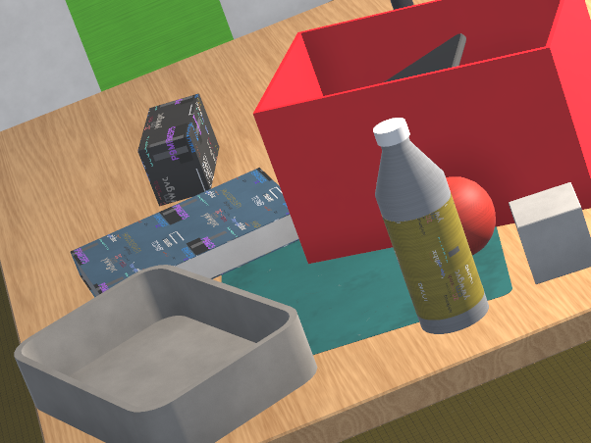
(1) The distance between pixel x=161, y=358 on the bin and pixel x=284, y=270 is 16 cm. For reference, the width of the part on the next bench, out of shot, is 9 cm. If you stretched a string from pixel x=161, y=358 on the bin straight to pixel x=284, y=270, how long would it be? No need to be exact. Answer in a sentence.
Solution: As the crow flies, pixel x=161, y=358 on the bin to pixel x=284, y=270 is 16 cm.
